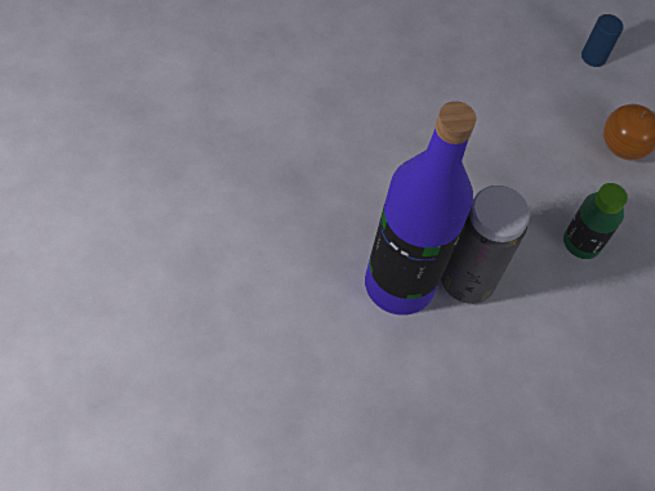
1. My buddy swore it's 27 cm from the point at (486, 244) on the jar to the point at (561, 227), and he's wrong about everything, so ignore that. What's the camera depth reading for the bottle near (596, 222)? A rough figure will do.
102 cm
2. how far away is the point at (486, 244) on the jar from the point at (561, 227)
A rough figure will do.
21 cm
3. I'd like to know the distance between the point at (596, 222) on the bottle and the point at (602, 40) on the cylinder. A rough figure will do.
27 cm
